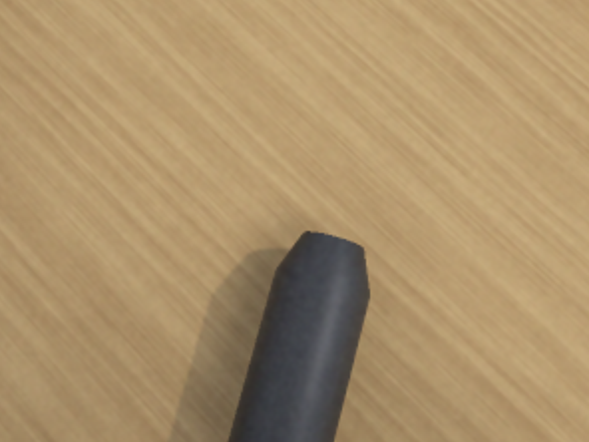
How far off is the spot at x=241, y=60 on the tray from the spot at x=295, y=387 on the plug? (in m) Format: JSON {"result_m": 0.06}
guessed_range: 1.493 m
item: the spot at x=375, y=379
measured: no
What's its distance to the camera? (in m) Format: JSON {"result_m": 0.153}
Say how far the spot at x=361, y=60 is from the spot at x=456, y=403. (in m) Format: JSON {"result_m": 0.061}
